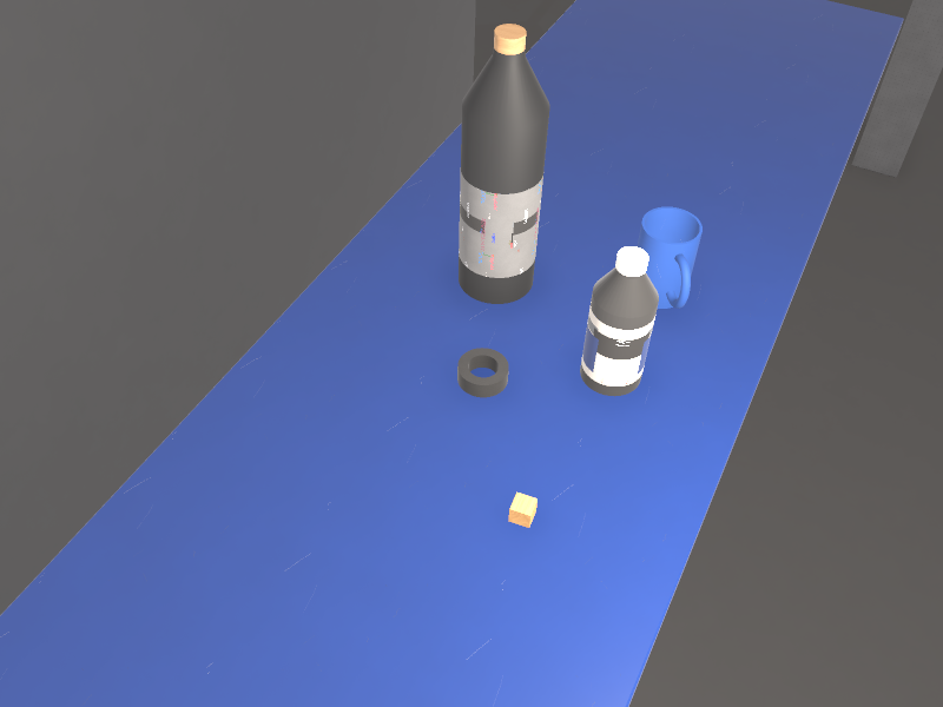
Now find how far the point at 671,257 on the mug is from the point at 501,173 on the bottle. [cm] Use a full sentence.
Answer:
Measured point to point, the point at 501,173 on the bottle and the point at 671,257 on the mug are 21.6 cm apart.
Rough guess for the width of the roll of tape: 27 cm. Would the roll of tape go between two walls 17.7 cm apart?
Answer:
Yes
